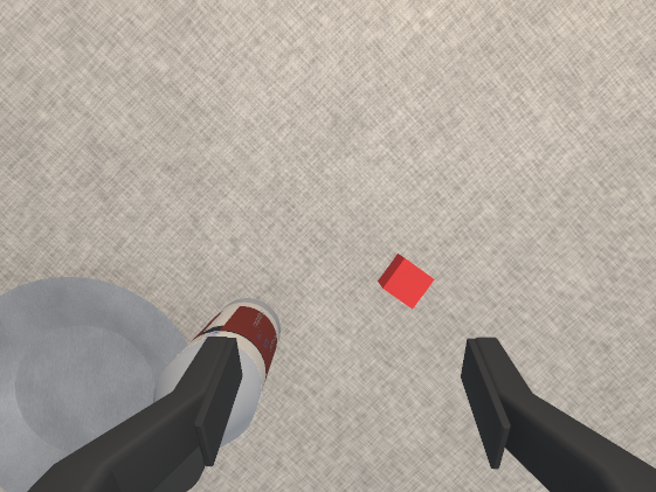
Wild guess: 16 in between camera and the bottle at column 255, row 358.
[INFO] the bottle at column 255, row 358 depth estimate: 10 in.
